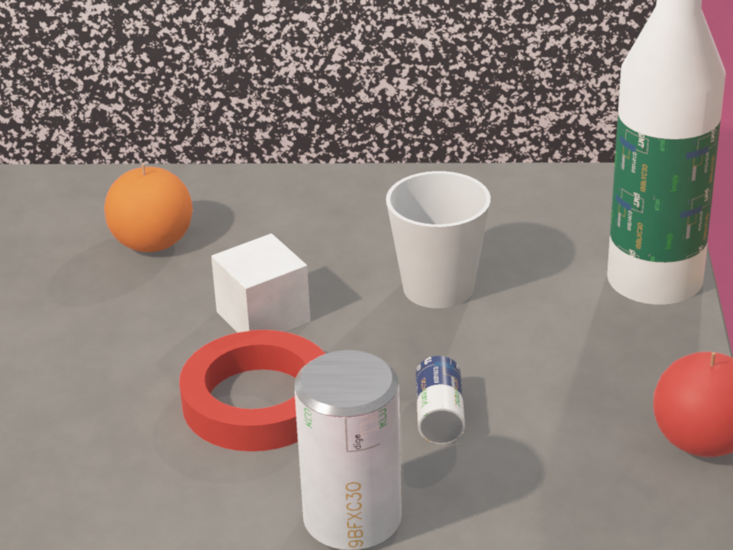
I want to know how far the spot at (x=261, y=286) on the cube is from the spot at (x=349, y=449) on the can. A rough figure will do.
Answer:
10 in
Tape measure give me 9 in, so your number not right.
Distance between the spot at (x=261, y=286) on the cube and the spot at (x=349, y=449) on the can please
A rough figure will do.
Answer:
9 in
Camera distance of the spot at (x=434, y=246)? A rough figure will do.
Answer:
45 in
